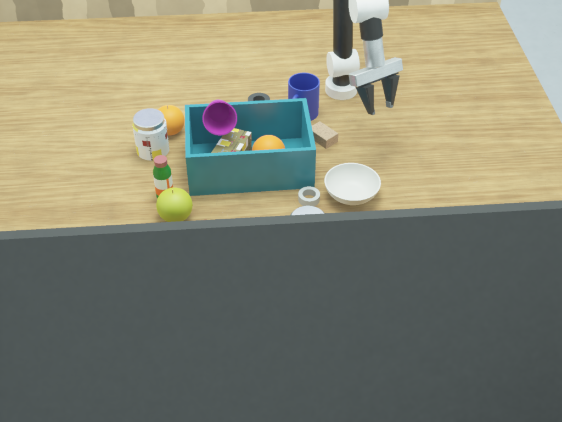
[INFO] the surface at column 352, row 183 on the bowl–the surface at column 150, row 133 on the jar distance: 50 centimeters
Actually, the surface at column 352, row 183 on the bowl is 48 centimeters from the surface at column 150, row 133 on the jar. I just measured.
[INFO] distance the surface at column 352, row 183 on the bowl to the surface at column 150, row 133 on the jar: 48 centimeters
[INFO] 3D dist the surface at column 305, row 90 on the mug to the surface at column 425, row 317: 70 centimeters
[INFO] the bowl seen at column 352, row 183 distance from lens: 187 centimeters
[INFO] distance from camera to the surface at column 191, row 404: 167 centimeters
